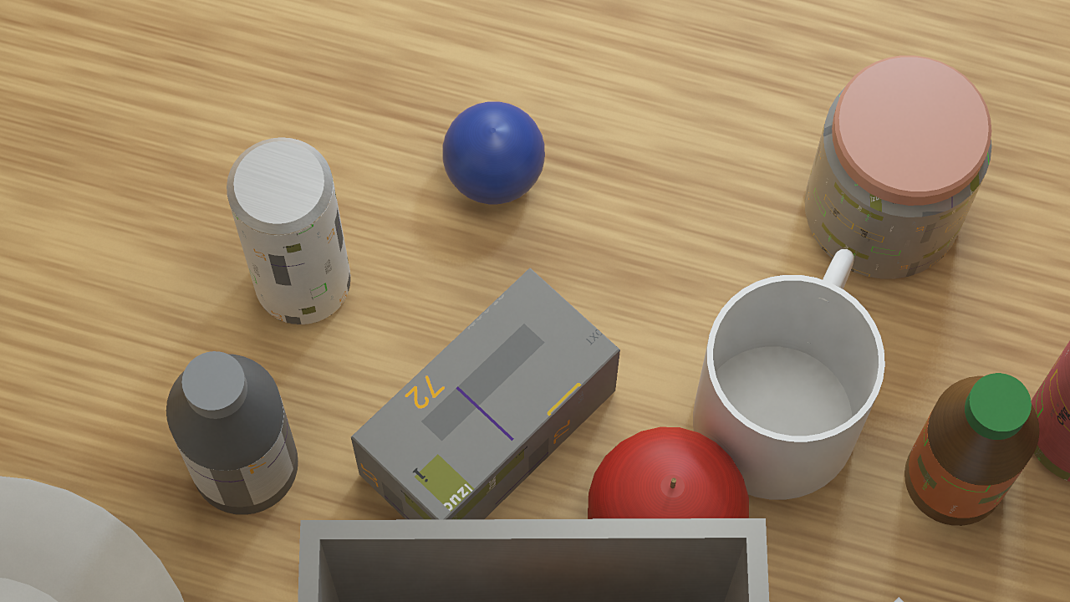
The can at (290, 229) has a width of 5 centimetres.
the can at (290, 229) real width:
5 centimetres.
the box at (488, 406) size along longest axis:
14 centimetres.
